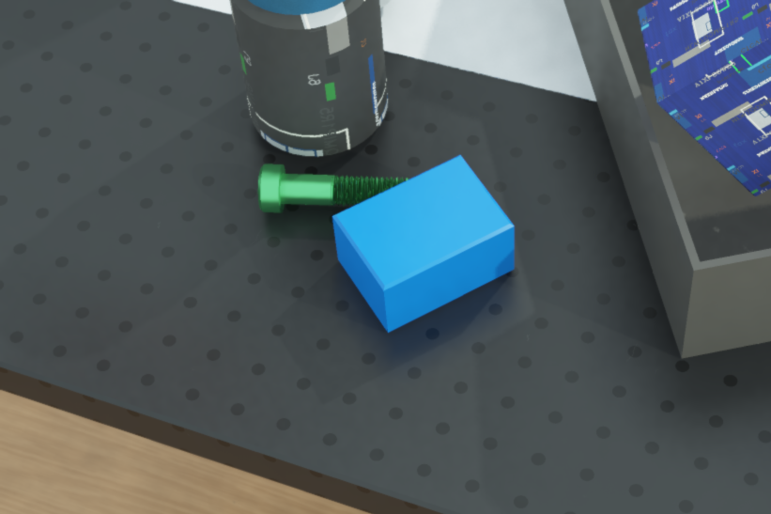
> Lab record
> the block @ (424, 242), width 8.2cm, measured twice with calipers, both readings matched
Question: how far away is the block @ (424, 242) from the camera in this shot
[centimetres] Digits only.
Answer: 91

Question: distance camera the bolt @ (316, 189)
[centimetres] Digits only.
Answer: 95.6

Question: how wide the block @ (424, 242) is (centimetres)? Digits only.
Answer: 8.2

